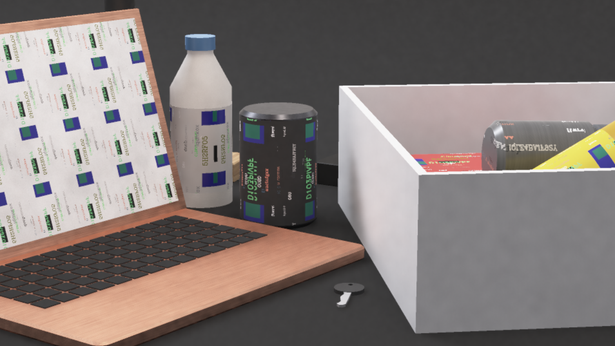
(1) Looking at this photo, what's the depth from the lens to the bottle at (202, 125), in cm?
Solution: Approximately 138 centimeters
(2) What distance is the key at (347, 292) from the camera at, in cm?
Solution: Approximately 112 centimeters
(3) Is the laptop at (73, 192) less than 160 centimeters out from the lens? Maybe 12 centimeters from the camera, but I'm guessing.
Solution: Yes
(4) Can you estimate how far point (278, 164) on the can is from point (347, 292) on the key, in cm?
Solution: Approximately 21 centimeters
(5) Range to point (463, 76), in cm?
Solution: Approximately 223 centimeters
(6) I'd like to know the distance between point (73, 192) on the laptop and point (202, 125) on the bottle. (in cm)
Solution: Approximately 18 centimeters
